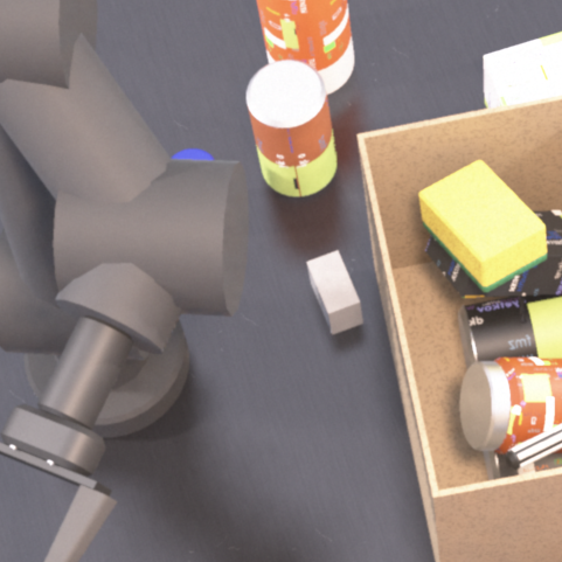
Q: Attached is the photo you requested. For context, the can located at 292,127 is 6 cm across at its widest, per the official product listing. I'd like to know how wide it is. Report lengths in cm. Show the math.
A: Actual span ~ 6.0 cm (from the question)
So the width is 6.0 cm.
